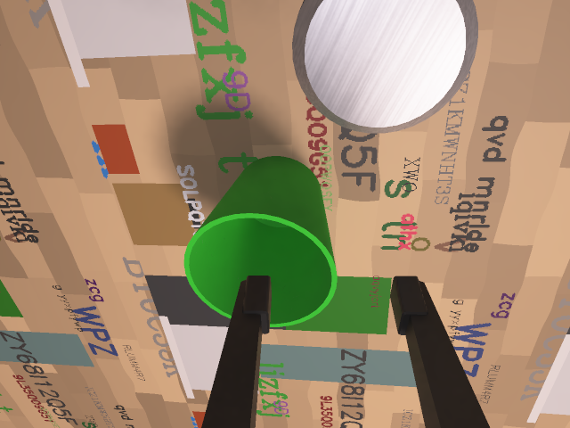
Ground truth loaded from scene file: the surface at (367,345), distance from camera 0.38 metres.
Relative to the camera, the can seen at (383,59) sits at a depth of 0.12 metres.
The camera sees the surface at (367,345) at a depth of 0.38 metres.
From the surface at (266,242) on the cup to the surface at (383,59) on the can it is 0.2 metres.
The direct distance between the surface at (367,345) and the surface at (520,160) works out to 0.2 metres.
